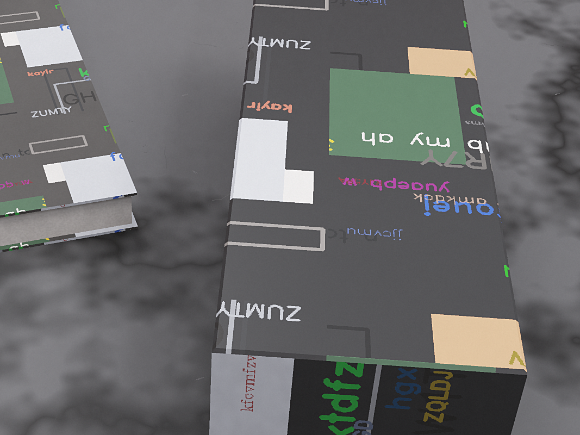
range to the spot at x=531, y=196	42.7 cm.
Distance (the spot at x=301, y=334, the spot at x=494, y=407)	4.7 cm.
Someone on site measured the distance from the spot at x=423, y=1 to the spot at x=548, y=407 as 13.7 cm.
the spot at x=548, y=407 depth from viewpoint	34.6 cm.
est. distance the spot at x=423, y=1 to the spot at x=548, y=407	13.7 cm.
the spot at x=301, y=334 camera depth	26 cm.
